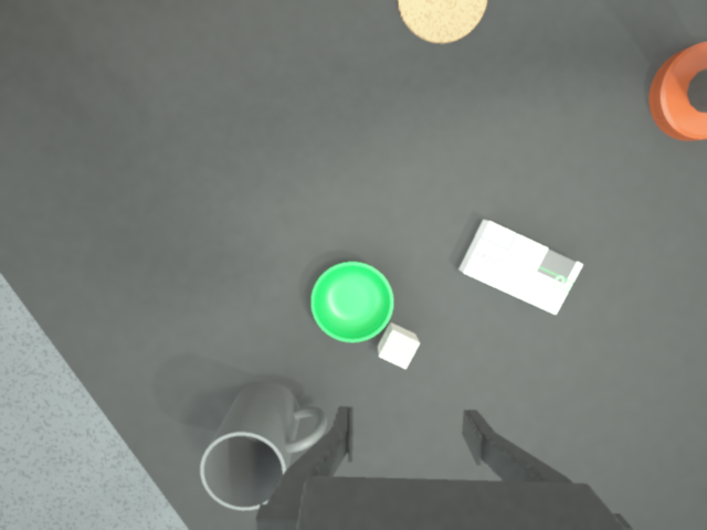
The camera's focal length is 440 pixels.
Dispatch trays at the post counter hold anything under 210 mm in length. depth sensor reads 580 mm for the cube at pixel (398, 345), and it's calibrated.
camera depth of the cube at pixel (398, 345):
580 mm
